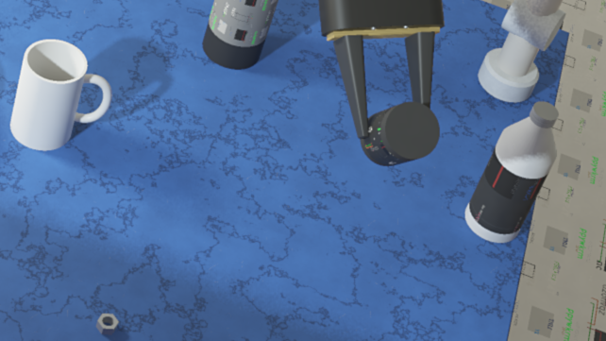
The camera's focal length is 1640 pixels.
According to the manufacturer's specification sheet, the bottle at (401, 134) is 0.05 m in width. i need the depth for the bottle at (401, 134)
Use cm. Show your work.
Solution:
True size ≈ 5.0 cm (from the question)
Opposite edges: (390, 107), (408, 160)
Size in the image = √((408 − 390)² + (160 − 107)²) = 56 px
Distance = focal length × true size / size in the image = 1640 × 5.0 / 56 = 146.4 cm
